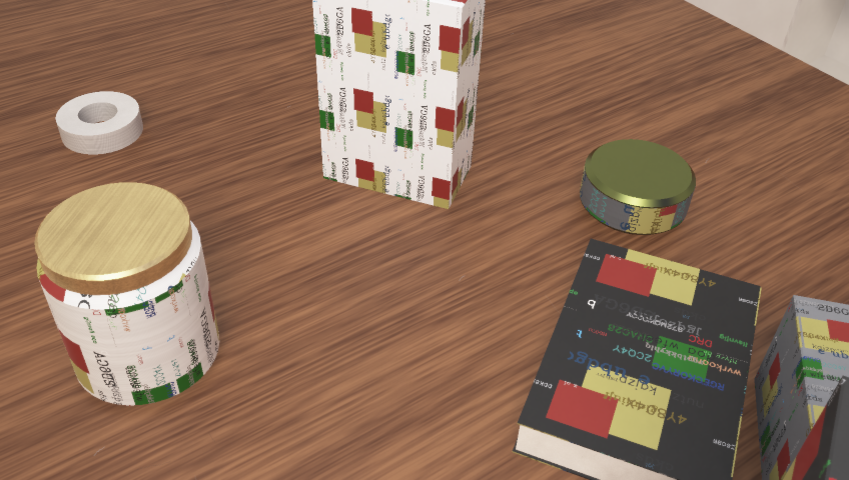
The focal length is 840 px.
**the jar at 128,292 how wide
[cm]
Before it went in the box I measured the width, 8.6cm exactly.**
8.6cm

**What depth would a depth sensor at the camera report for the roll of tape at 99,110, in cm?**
about 72.3cm

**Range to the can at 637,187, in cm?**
about 62.7cm

